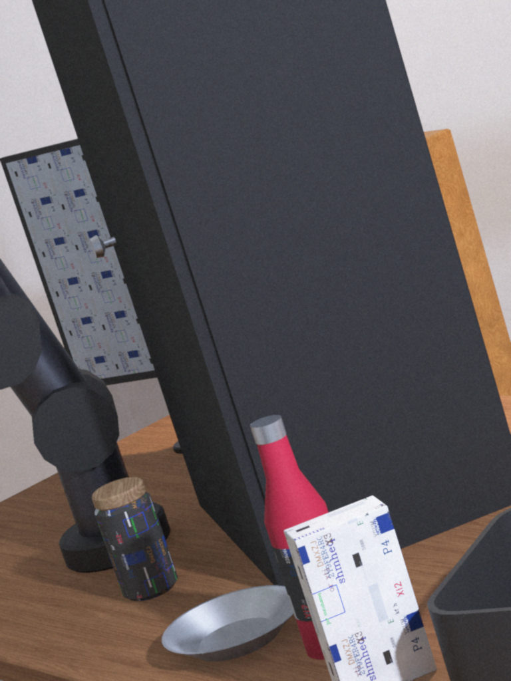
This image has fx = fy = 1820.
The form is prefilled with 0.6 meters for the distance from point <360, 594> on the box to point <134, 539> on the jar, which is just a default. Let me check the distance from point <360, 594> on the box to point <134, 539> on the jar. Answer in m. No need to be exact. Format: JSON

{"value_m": 0.5}

